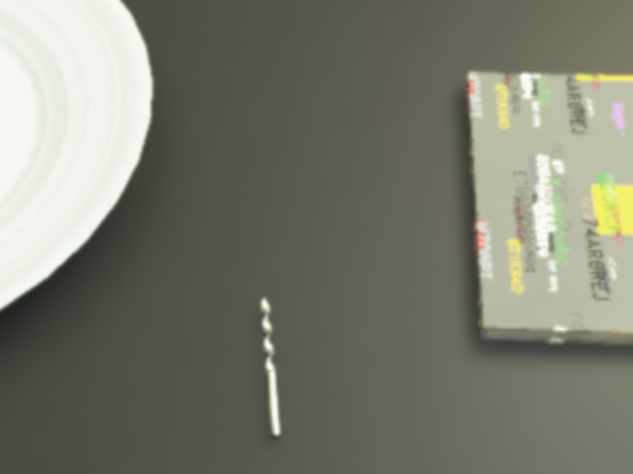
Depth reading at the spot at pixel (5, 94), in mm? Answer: It's about 520 millimetres away.
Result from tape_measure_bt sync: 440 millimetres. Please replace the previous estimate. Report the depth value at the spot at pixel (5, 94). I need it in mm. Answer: According to the information above, 440 millimetres.
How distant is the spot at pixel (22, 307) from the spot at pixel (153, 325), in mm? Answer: Straight line: 47 millimetres.
